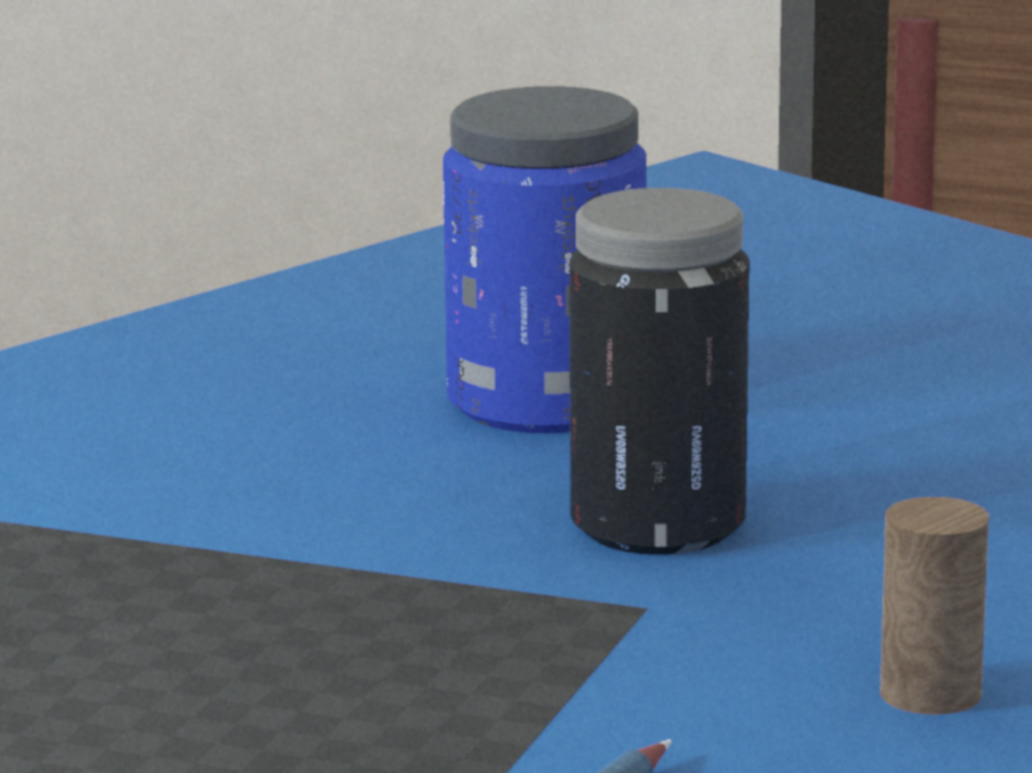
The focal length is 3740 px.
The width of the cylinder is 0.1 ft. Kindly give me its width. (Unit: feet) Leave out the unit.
0.1
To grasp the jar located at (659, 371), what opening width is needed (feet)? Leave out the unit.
0.2
